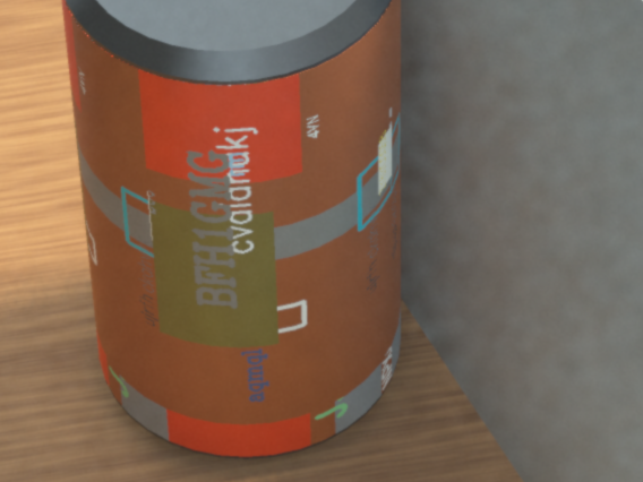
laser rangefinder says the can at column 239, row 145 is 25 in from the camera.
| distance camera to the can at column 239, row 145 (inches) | 25 |
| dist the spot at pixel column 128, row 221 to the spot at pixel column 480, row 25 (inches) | 3 |
